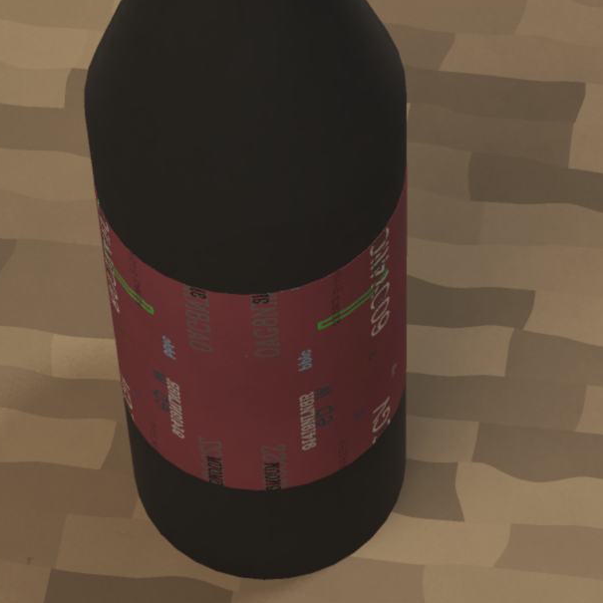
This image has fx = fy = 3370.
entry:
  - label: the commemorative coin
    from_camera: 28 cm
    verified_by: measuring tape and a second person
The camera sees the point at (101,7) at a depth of 81 cm.
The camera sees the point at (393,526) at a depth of 73.3 cm.
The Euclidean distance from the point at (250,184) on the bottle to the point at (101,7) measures 21.5 cm.
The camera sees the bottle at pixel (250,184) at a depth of 60.4 cm.
